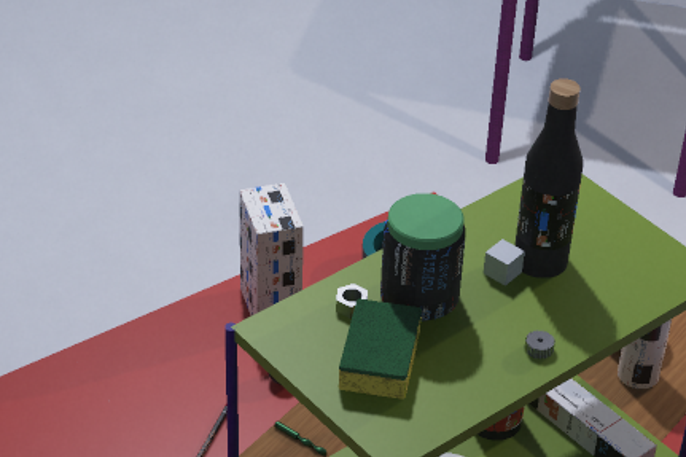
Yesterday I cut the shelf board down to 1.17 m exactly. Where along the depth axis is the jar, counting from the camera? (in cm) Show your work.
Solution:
Physical size ≈ 8.2 cm
Edges: (382, 253), (461, 258)
Size in the image = √((461 − 382)² + (258 − 253)²) = 79 px
Focal length ≈ 1750 px
Depth = focal length × physical size / size in the image = 1750 × 8.2 / 79 = 181.6 cm
